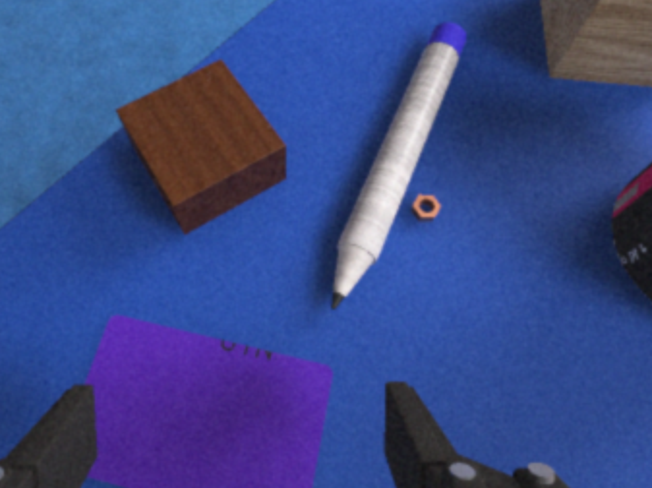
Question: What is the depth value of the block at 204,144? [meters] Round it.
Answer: 0.21 m

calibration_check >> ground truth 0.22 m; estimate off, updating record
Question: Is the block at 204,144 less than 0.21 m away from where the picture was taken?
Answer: no

